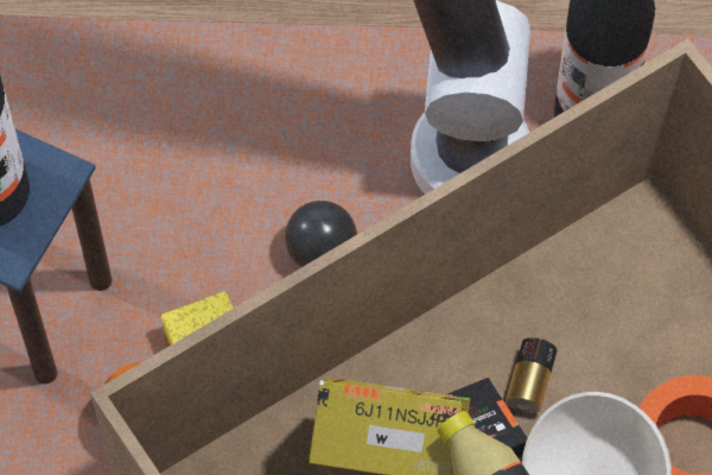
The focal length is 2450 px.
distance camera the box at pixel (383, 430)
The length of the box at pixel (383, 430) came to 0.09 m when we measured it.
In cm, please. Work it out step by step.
Real span: about 9.0 cm (your figure)
Opposite edges: (315, 419), (441, 438)
Span in the image = sqrt((441 - 315)^2 + (438 - 419)^2) = 127 px
Distance = focal length * real span / span in the image = 2450 * 9.0 / 127 = 173.6 cm
